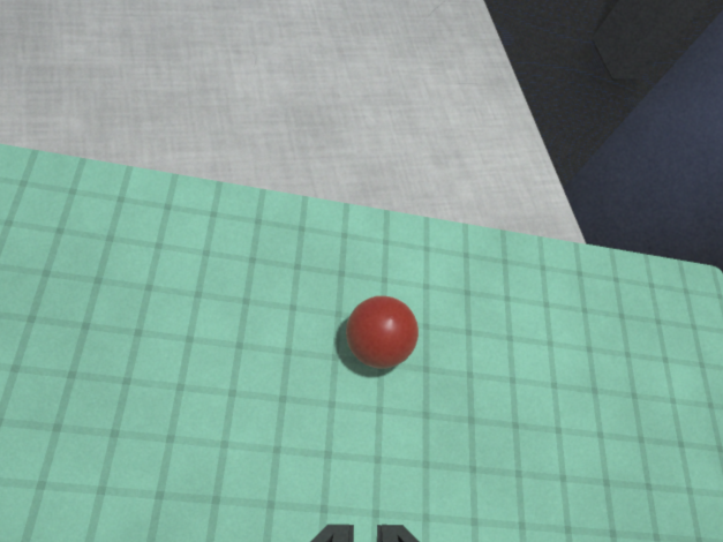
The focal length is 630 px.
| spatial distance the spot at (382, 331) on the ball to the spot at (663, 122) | 633 millimetres |
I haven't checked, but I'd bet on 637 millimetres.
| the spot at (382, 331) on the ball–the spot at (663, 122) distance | 633 millimetres |
